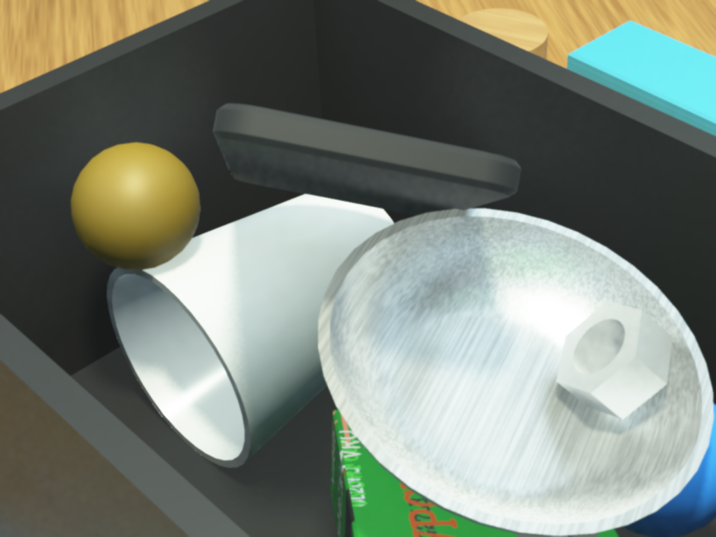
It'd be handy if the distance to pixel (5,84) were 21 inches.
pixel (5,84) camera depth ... 25.9 inches.
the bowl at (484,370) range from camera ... 13.7 inches.
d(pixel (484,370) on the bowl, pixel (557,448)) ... 1.2 inches.
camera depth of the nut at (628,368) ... 12.8 inches.
